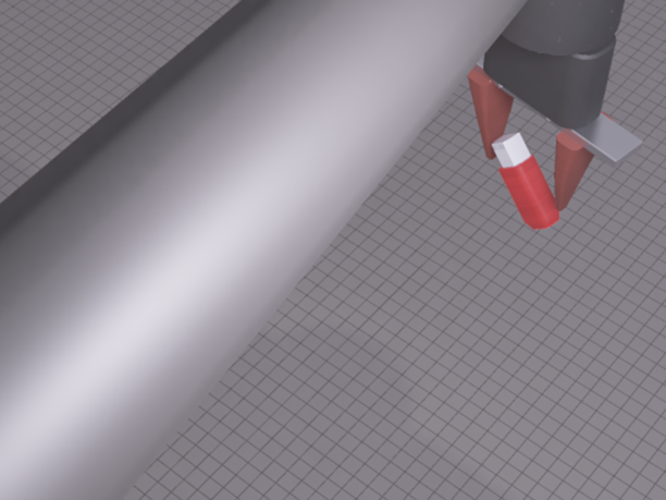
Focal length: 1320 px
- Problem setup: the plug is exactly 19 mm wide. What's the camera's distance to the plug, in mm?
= 652
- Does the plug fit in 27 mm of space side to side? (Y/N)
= Y.
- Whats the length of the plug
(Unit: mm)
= 51
